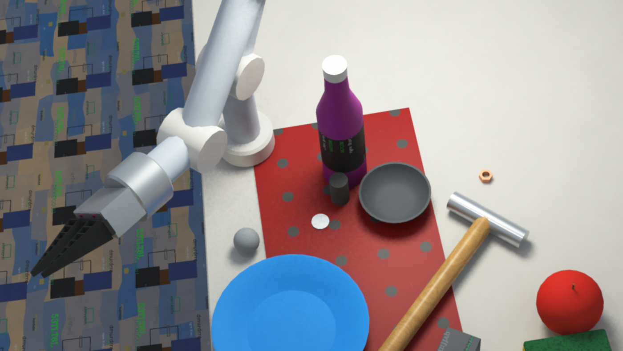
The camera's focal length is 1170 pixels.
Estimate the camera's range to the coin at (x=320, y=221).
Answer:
1.57 m
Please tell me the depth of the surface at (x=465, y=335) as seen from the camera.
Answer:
1.42 m
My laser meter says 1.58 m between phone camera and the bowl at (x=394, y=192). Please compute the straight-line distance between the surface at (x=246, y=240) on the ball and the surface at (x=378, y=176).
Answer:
0.2 m
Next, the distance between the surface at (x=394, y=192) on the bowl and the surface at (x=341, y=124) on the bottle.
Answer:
0.15 m
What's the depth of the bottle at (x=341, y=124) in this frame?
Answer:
1.48 m
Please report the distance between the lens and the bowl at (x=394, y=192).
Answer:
1.58 m
